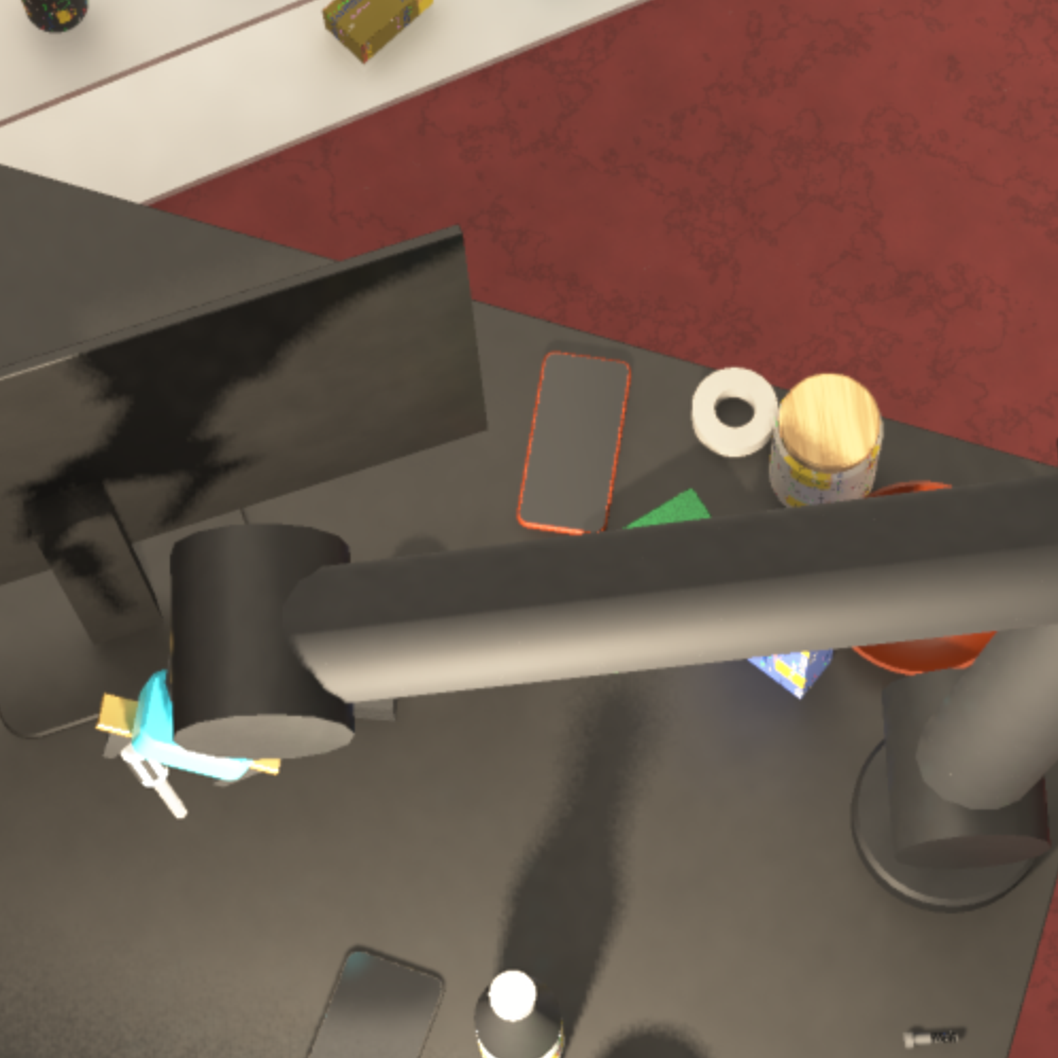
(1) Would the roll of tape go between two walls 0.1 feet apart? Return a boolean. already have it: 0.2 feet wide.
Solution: false
